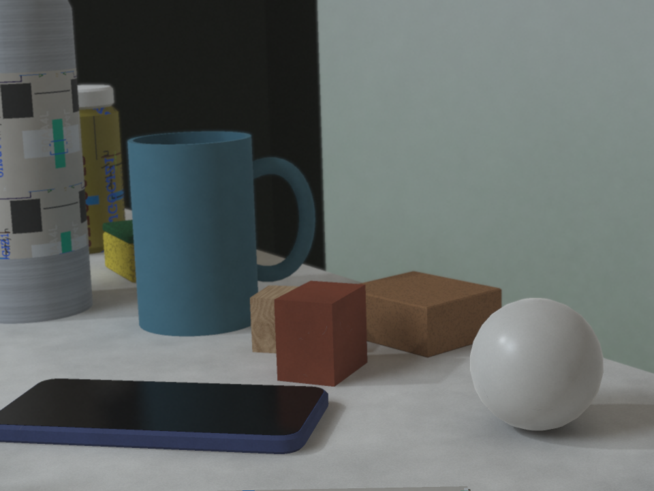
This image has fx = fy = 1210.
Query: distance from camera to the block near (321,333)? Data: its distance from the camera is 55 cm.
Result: 55 cm
